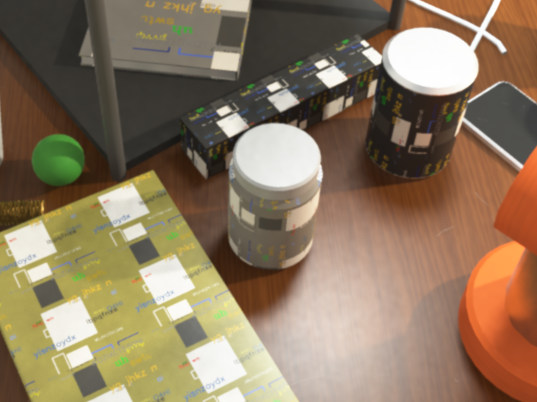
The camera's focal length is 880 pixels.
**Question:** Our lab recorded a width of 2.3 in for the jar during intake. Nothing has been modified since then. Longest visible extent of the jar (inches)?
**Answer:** roughly 4.1 in

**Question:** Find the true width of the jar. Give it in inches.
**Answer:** 2.3 in

